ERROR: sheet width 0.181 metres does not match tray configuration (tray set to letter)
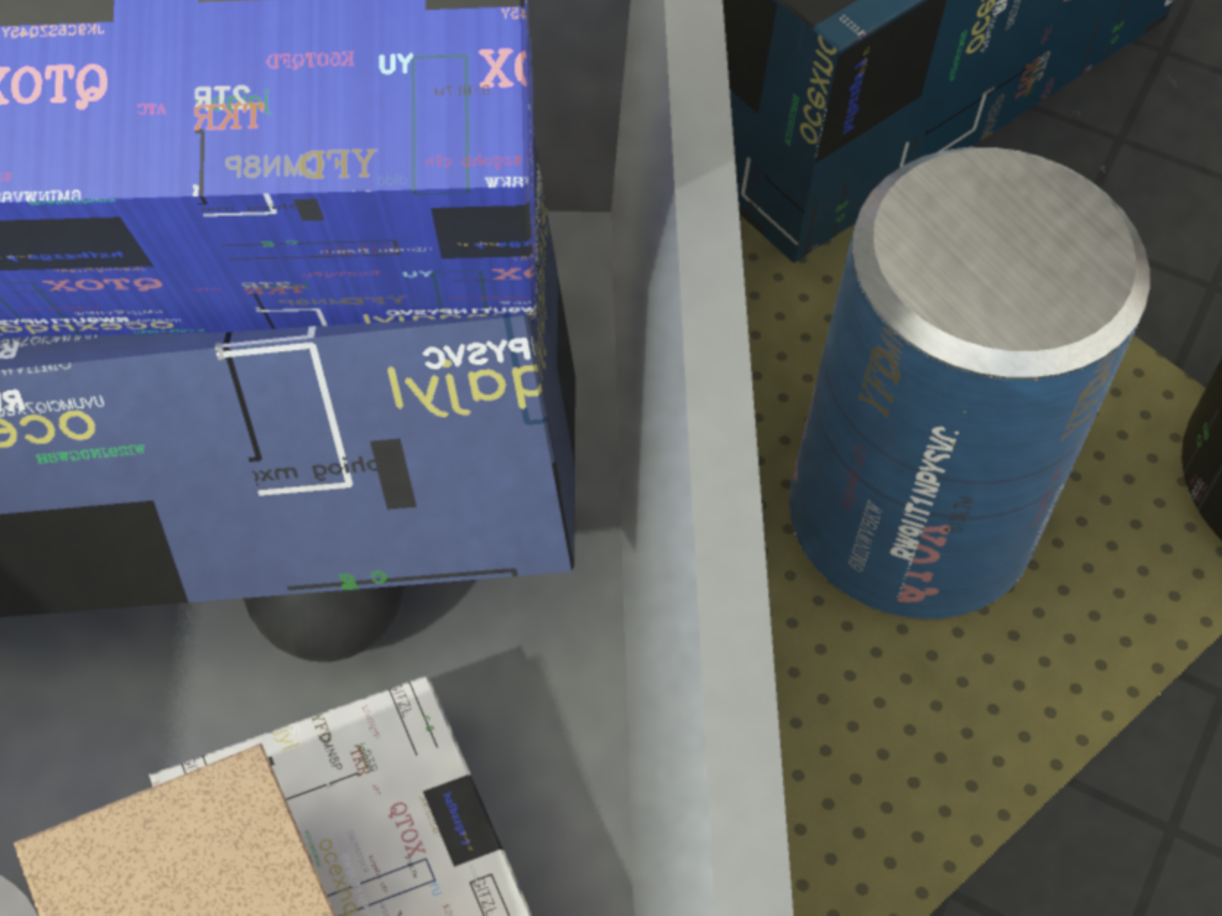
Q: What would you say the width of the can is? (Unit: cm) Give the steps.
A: Depth: about 48.4 cm
Edge pixels: (830, 325), (1083, 440)
Apparent size = sqrt((1083 - 830)^2 + (440 - 325)^2) = 278 px
Focal length: about 2060 px
Physical size = depth * apparent size / focal length = 48.4 * 278 / 2060 = 6.5 cm
